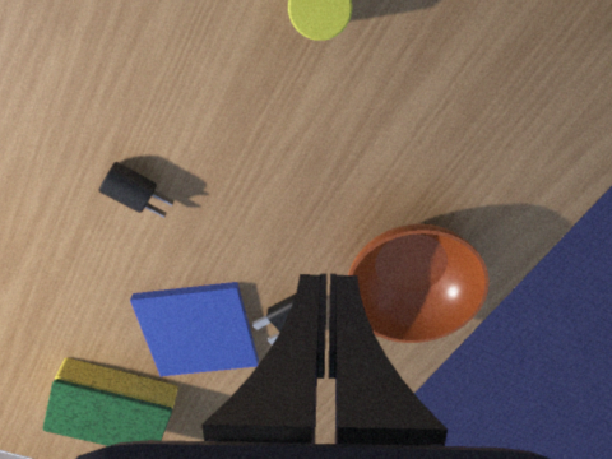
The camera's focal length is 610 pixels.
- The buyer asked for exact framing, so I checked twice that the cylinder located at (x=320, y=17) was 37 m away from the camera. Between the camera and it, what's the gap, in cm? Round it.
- It looks closer to 37 centimetres, so I'd double-check that 37 m.
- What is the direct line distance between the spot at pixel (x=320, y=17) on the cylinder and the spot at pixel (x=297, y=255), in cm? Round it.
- 20 centimetres
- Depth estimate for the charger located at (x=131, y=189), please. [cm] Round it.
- 45 centimetres
